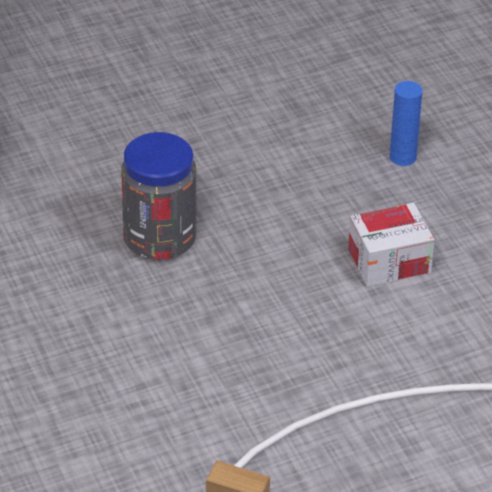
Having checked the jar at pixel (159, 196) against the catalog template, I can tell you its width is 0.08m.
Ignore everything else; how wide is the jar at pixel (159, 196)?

0.08m

